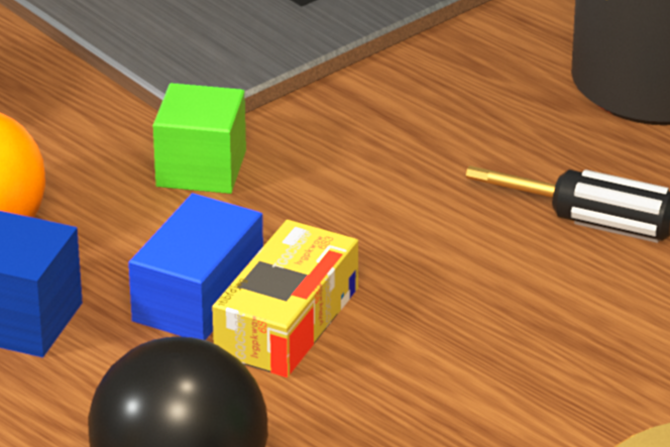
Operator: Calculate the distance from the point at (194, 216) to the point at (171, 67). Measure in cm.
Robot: 14.8 centimetres.
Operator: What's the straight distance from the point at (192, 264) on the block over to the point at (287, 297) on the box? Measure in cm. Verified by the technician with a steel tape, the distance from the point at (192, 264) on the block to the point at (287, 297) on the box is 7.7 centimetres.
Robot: 7.7 centimetres.
